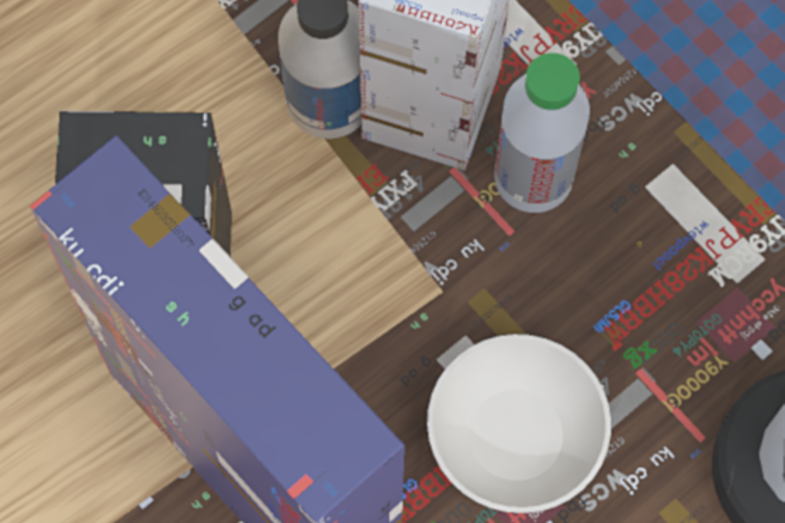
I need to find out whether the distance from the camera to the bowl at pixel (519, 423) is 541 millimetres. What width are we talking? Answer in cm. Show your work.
Distance ≈ 124.4 cm
Edges: (455, 359), (583, 487)
Size in the image = √((583 - 455)² + (487 - 359)²) = 181 px
Focal length ≈ 2090 px
Physical size = distance · size in the image / focal length = 124.4 · 181 / 2090 = 10.8 cm
